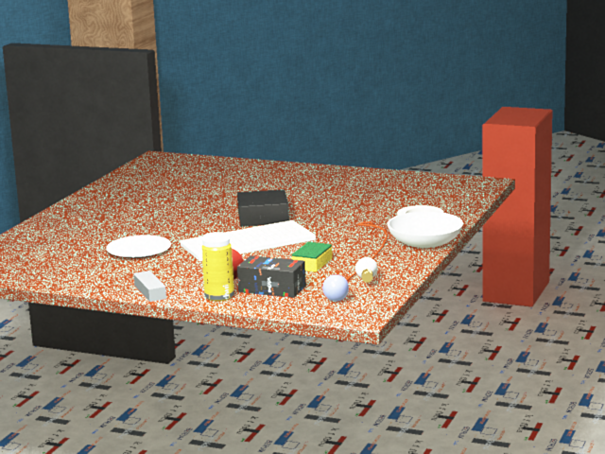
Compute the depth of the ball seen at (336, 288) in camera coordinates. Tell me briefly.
Close to 3.2 metres.

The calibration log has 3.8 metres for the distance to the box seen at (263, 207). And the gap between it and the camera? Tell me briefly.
The camera is 3.8 metres from the box seen at (263, 207).

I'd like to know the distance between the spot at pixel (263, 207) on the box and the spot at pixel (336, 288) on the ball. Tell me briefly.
I get 0.6 metres.

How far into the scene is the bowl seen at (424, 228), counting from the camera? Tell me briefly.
3.7 metres.

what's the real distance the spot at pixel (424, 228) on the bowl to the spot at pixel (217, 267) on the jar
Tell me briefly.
It comes to 0.65 metres.

